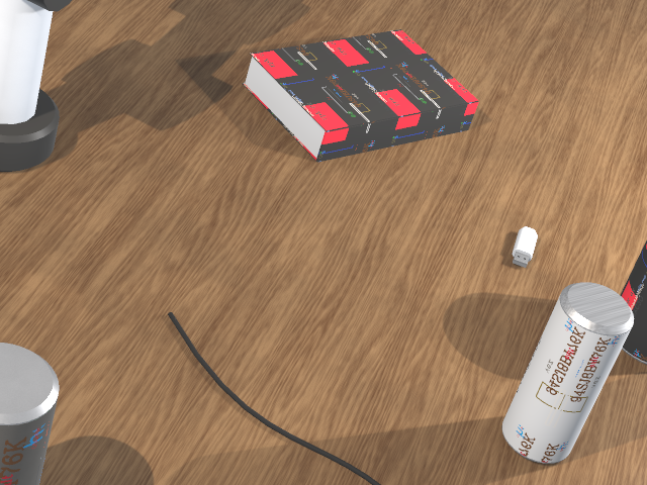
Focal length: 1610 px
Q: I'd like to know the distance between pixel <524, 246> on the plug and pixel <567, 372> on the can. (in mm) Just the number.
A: 259
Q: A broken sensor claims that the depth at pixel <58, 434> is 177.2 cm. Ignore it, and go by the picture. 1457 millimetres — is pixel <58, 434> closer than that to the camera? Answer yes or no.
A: Yes.
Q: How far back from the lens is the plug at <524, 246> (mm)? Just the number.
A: 1347
